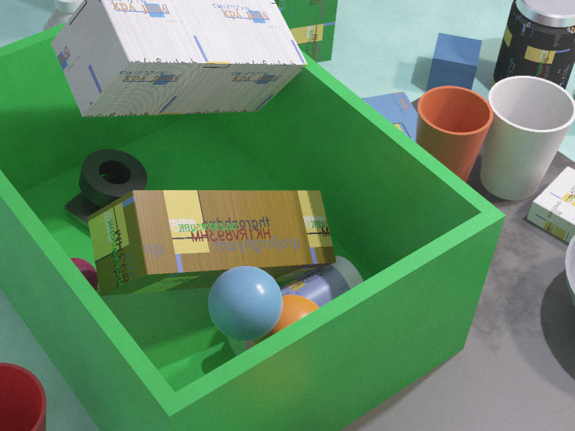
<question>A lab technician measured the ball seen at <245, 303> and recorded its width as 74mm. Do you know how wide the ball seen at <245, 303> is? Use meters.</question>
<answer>0.074</answer>
